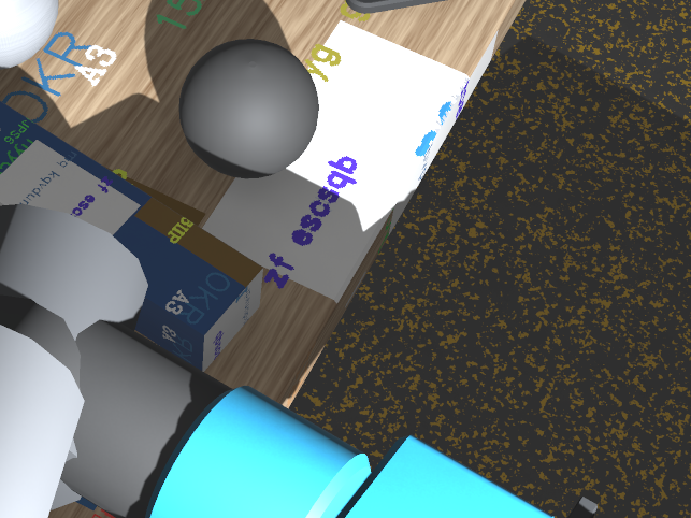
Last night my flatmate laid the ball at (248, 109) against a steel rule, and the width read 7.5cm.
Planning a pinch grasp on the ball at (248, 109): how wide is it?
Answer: 7.5cm
